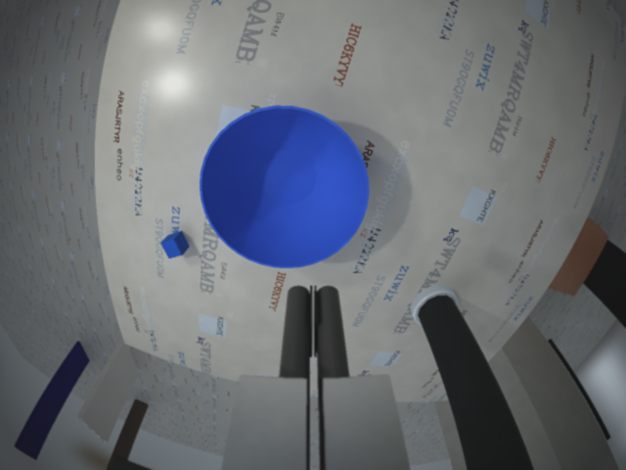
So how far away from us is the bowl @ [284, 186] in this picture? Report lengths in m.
0.354 metres

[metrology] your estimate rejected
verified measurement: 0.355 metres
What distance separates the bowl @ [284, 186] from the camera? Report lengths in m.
0.355 metres

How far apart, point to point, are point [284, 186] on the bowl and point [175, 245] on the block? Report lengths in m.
0.191 metres

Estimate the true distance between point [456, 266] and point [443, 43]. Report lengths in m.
0.362 metres

